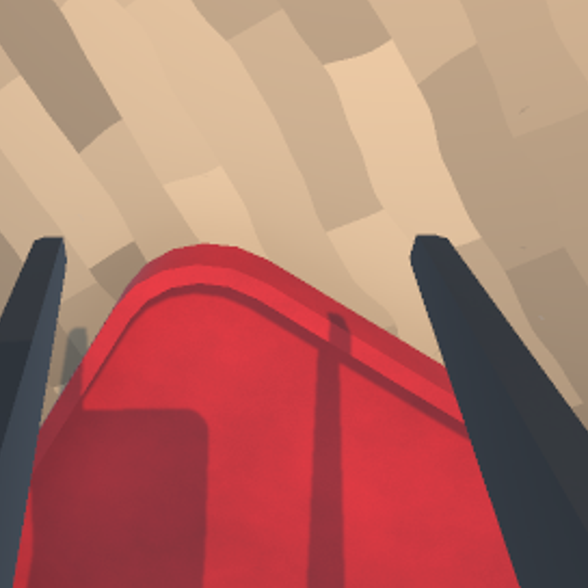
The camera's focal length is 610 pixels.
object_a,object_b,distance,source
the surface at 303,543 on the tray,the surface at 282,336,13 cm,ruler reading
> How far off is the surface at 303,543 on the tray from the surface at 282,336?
Using the given value, 13 cm.
